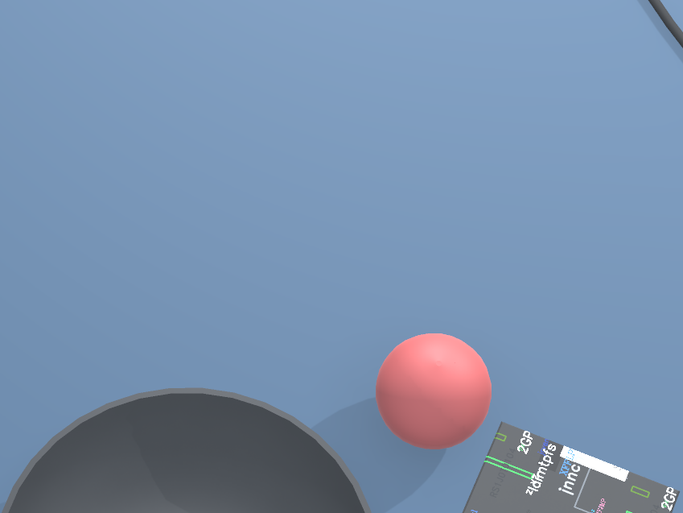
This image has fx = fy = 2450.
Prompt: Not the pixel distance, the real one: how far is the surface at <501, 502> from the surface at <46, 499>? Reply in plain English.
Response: Straight-line distance, the surface at <501, 502> to the surface at <46, 499>: 279 mm.

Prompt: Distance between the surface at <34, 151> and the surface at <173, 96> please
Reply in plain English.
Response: The straight-line distance between the surface at <34, 151> and the surface at <173, 96> is 81 mm.

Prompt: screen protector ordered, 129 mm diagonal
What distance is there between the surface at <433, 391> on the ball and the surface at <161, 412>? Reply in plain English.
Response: The segment joining the surface at <433, 391> on the ball and the surface at <161, 412> has a length of 131 mm.

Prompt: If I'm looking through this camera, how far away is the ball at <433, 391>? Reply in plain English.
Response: The camera sees the ball at <433, 391> at a depth of 1171 mm.

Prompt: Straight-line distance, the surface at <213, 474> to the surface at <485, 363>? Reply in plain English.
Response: Taking depth into account, the surface at <213, 474> and the surface at <485, 363> are 154 mm apart.

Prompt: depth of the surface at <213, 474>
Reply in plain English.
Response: Seen from the camera, the surface at <213, 474> lies at a depth of 1189 mm.

